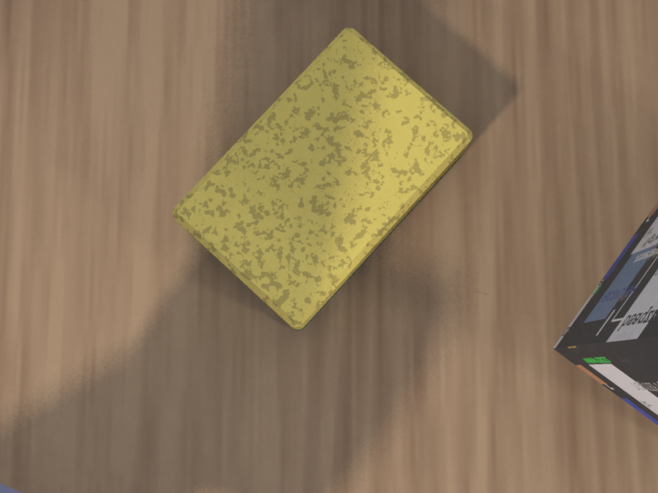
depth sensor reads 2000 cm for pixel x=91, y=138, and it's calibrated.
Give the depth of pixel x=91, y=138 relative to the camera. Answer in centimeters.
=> Roughly 32.4 cm. The 2000 cm figure must have the wrong number or unit.
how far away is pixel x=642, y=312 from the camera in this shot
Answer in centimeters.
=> ~24 cm
